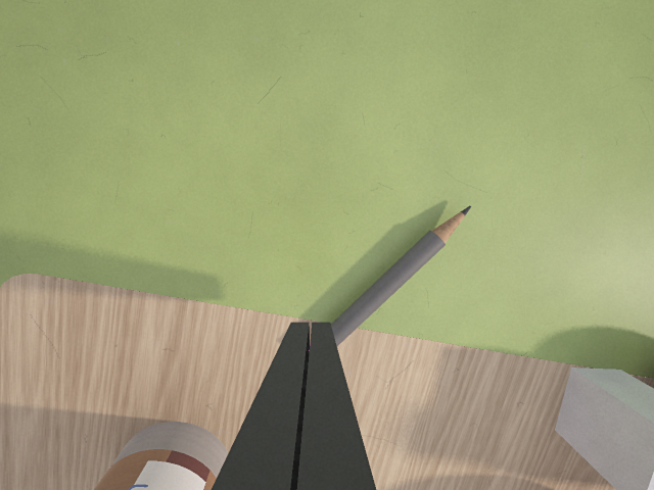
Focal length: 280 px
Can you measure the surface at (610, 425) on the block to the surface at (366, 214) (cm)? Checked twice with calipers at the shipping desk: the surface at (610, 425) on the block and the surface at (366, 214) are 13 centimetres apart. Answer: 13
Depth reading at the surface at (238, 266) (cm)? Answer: 11
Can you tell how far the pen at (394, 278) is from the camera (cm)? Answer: 11
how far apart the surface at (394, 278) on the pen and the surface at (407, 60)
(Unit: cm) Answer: 8
